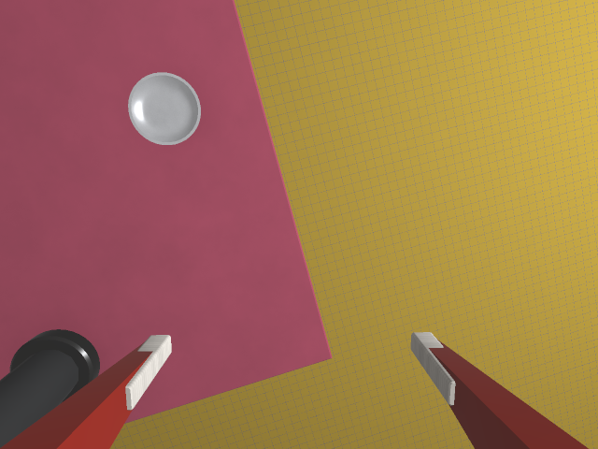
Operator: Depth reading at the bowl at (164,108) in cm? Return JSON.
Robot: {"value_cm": 38.4}
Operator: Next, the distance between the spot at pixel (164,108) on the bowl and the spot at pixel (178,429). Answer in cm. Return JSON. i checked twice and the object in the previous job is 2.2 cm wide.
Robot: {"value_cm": 109.8}
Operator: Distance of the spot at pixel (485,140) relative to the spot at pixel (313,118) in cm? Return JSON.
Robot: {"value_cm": 54.7}
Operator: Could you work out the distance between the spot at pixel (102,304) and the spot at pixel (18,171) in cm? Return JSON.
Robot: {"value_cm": 17.3}
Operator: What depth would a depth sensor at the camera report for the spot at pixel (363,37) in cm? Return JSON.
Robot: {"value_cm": 99.8}
